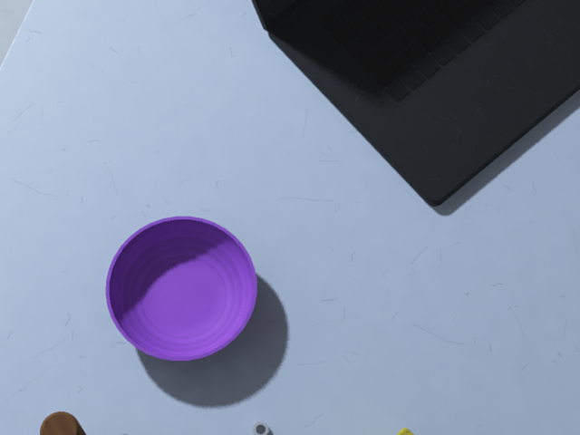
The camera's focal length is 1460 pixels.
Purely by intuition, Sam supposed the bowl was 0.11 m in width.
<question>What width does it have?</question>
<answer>Somewhere near 0.13 m.</answer>
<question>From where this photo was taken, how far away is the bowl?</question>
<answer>About 1.3 m.</answer>
